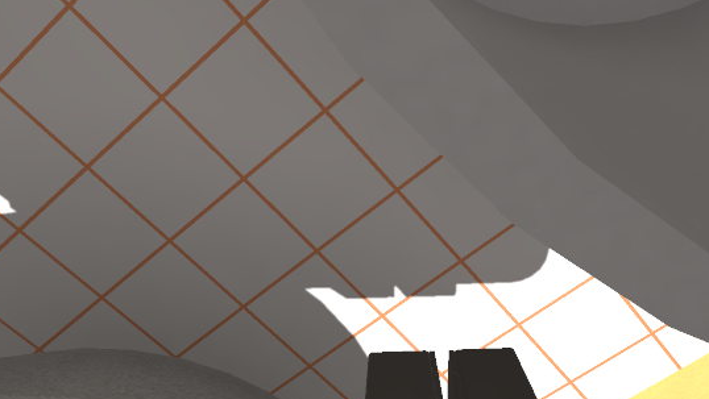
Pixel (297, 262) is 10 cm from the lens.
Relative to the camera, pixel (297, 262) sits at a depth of 10 cm.
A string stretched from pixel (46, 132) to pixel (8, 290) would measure 2.9 cm.
